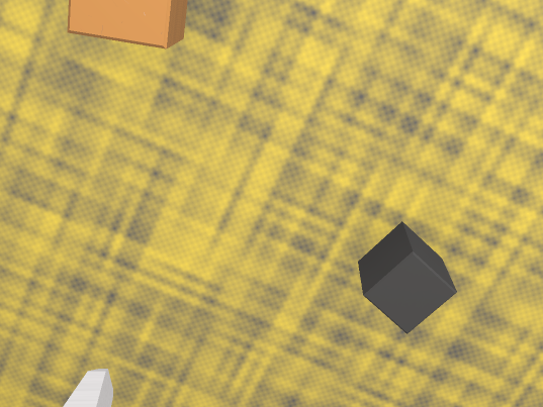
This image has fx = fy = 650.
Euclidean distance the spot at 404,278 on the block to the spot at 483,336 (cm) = 5.1
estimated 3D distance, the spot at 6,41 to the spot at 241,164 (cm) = 7.7
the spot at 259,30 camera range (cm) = 18.6
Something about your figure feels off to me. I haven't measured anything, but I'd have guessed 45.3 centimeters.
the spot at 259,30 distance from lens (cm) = 18.6
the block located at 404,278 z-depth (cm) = 18.4
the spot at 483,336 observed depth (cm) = 21.6
